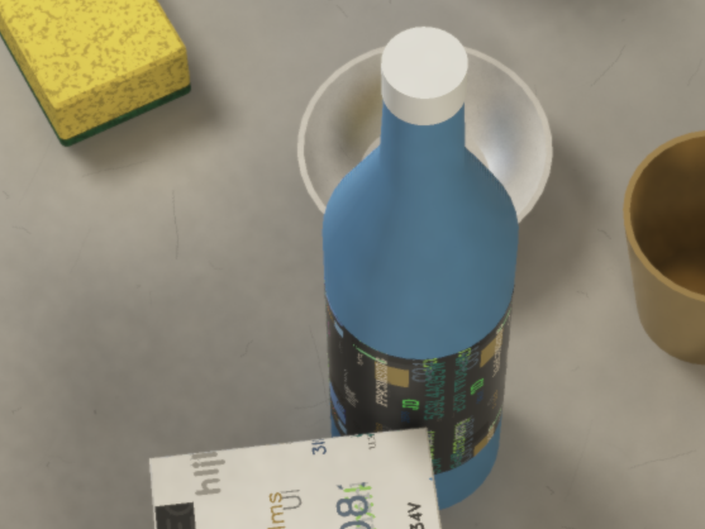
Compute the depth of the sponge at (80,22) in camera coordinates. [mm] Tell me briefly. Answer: Maybe 1162mm.
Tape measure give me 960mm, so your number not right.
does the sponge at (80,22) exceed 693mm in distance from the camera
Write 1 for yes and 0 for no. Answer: 1
